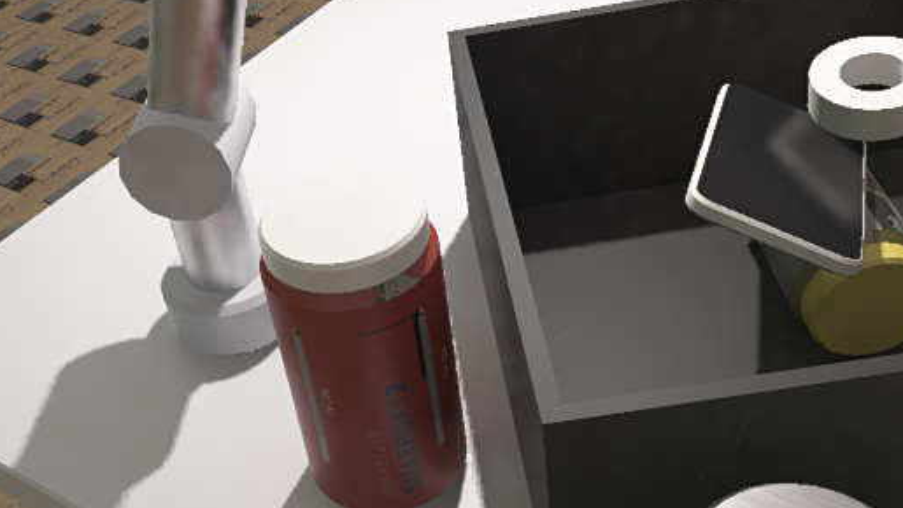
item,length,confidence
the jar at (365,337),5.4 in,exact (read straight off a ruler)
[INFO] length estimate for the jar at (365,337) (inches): 5.4
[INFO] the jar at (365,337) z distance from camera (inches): 17.1
